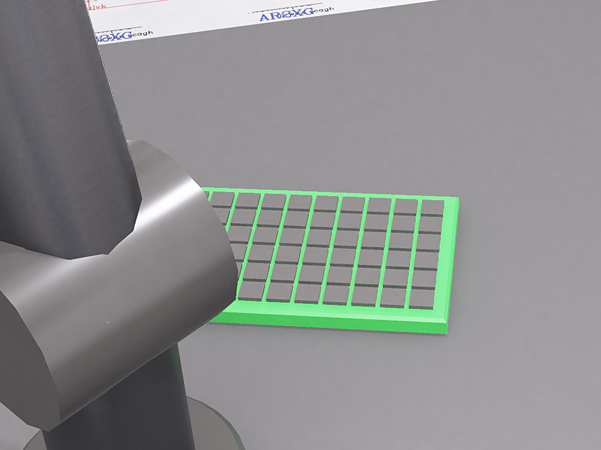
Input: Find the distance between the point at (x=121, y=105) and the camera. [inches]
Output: 46.6 inches.
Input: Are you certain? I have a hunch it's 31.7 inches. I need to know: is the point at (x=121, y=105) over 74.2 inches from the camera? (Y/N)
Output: N.
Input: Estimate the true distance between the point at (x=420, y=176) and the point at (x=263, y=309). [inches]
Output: 7.5 inches.
